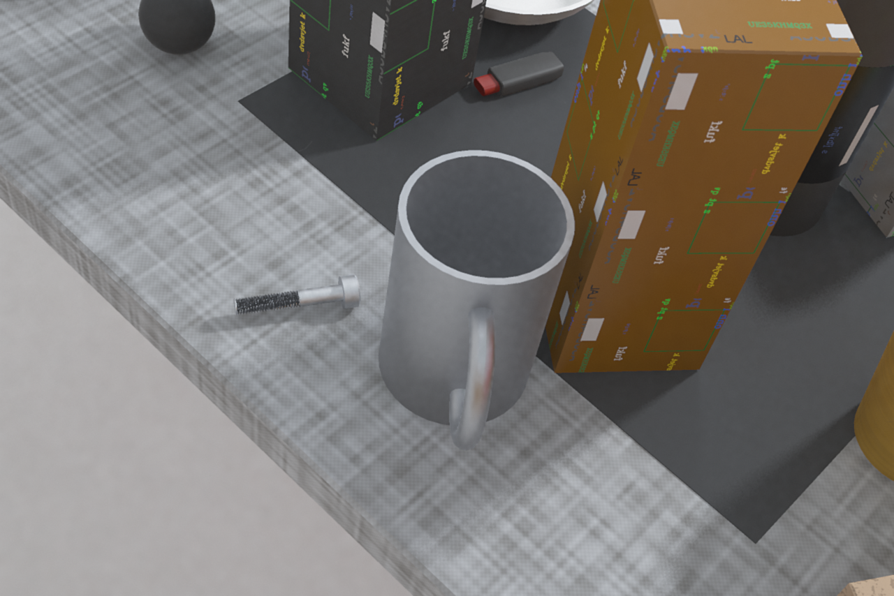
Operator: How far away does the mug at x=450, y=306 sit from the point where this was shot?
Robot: 451 mm
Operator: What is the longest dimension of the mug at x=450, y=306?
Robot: 120 mm
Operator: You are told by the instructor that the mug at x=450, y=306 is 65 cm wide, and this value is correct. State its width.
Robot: It looks closer to 65 mm, so I'd double-check that 65 cm.
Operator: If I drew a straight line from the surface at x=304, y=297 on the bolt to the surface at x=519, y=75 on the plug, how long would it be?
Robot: 194 mm
